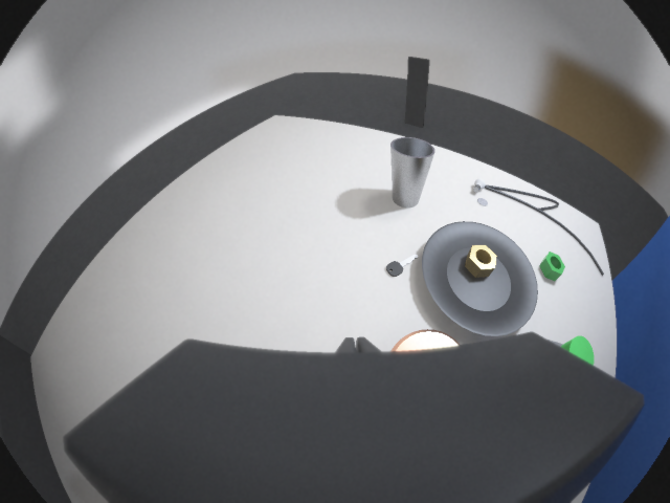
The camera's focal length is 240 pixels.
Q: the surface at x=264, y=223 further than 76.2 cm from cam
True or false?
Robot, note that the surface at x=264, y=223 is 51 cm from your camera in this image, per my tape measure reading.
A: False
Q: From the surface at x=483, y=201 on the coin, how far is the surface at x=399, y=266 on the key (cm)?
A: 30.8
